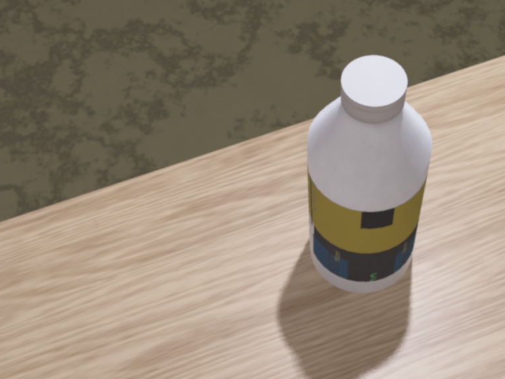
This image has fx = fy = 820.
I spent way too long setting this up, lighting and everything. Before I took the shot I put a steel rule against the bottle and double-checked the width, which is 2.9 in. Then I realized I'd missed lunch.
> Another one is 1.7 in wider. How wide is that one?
4.6 in
